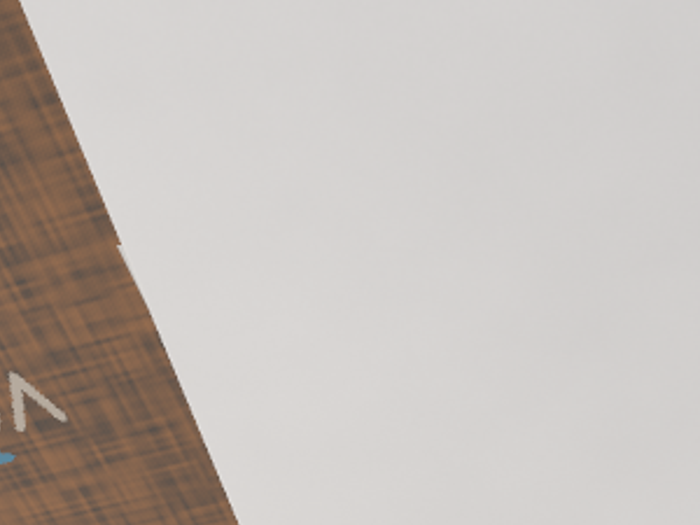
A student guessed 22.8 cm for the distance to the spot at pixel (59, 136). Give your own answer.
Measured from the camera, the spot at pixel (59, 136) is 20.5 cm away.
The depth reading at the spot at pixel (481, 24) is 16.1 cm.
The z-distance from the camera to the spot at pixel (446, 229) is 18 cm.
